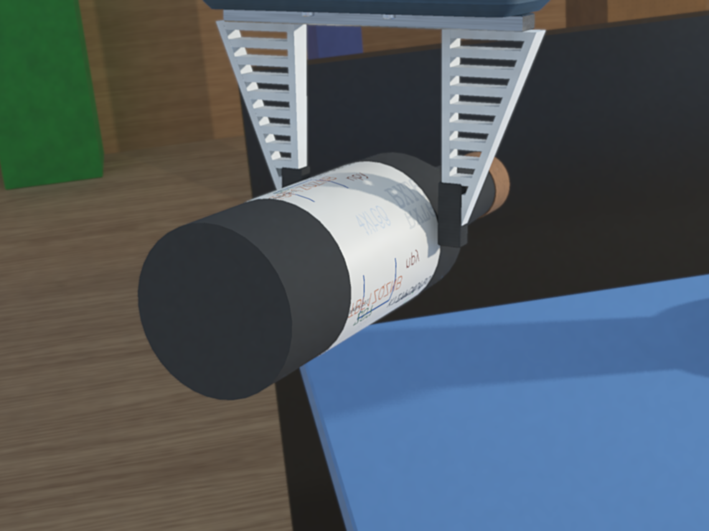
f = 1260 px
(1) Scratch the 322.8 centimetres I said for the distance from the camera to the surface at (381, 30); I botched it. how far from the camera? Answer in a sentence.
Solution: The distance between the lens and the surface at (381, 30) is 359.2 centimetres.
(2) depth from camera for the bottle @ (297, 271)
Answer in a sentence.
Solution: The z-distance from the camera to the bottle @ (297, 271) is 40.2 centimetres.
